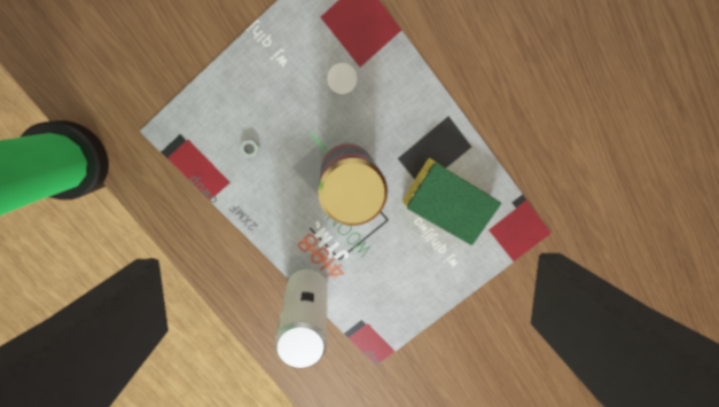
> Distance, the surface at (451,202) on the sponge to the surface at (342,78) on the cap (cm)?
Straight line: 19 cm.
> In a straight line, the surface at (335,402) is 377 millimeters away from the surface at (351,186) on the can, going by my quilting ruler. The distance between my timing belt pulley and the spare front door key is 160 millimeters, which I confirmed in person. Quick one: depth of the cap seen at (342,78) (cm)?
42.9 cm.
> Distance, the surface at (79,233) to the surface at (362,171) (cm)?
I get 124.5 cm.
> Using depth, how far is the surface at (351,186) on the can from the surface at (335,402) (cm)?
The answer is 37.7 cm.
